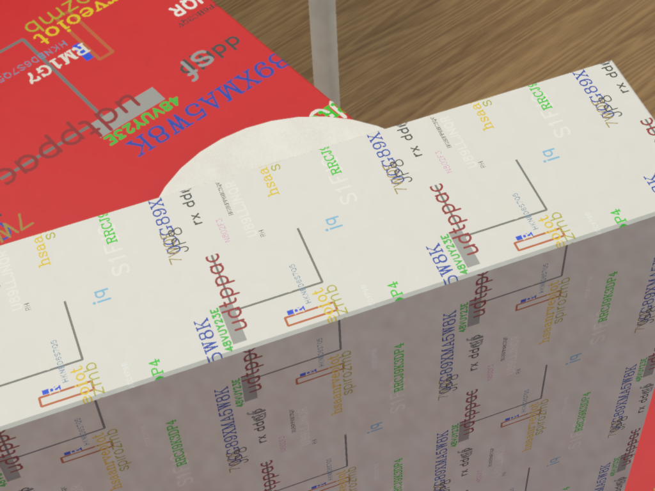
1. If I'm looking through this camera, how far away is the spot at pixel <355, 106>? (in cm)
170.3
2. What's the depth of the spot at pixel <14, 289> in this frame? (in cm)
35
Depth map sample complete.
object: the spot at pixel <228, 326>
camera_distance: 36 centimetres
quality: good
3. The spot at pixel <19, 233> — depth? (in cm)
81.2
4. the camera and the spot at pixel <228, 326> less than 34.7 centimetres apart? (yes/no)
No.
